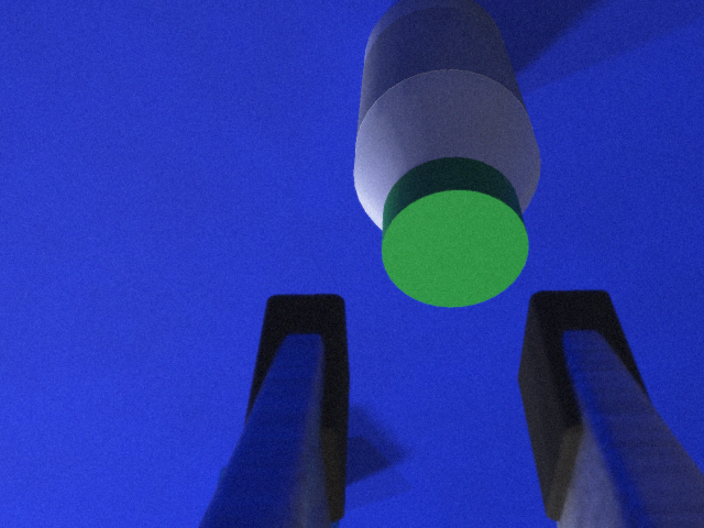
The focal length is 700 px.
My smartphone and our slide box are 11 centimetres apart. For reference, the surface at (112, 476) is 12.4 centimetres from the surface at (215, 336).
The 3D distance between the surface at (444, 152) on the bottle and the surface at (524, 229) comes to 2.3 centimetres.
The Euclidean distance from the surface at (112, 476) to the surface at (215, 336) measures 12.4 centimetres.
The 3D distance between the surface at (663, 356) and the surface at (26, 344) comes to 27.7 centimetres.
